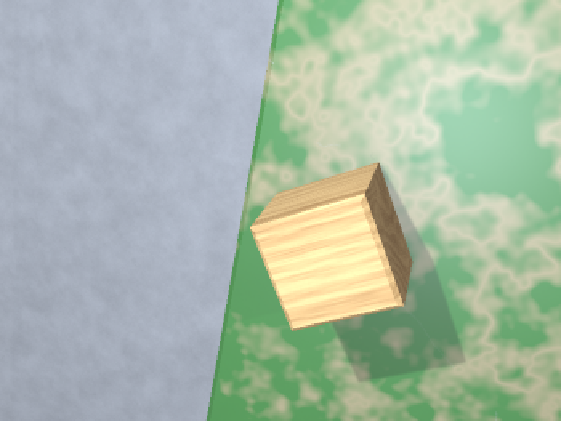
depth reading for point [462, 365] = 237 mm
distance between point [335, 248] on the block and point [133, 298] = 1229 mm
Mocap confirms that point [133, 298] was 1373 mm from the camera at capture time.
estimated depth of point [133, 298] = 1373 mm
